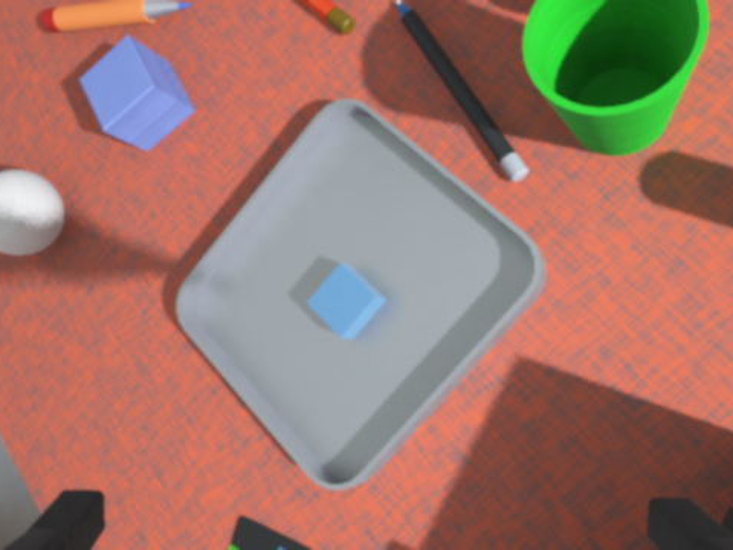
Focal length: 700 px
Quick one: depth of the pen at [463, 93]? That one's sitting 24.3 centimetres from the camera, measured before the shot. 24.3 centimetres
